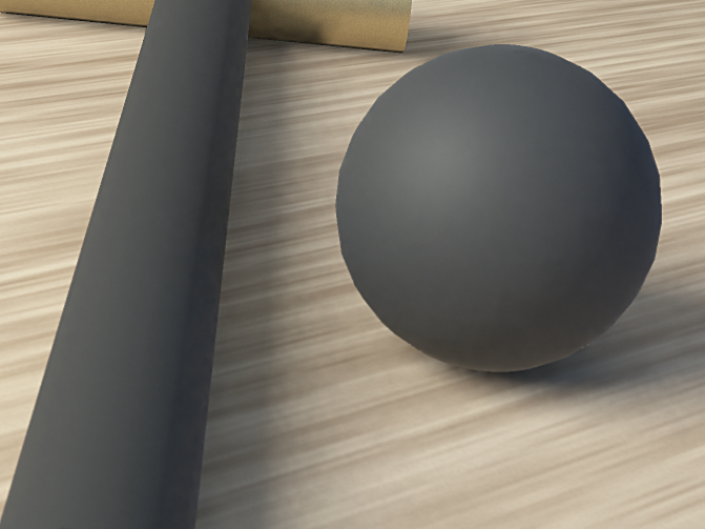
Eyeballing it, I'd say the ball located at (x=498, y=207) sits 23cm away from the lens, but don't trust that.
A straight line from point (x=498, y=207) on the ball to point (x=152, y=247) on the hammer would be 6cm long.
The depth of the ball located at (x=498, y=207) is 27cm.
